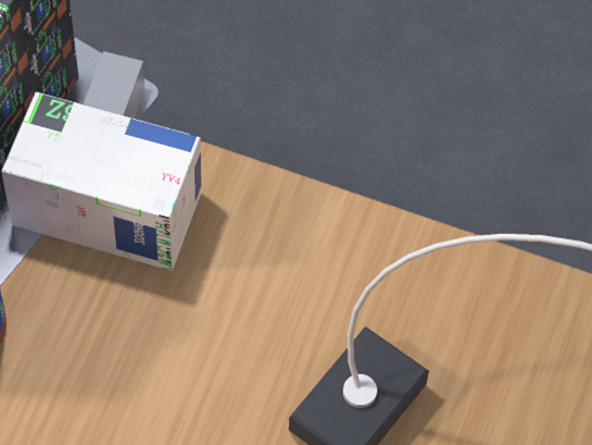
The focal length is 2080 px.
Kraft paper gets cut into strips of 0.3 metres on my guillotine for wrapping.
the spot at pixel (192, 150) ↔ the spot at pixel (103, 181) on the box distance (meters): 0.07
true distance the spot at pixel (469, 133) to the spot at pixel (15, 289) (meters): 1.14
